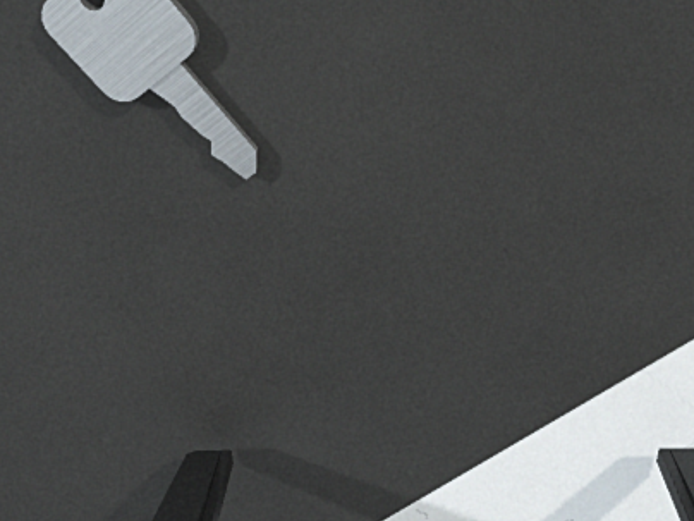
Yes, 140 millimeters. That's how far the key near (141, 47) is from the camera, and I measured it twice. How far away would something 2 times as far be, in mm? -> 280 millimeters
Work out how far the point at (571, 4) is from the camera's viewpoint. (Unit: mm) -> 135 millimeters
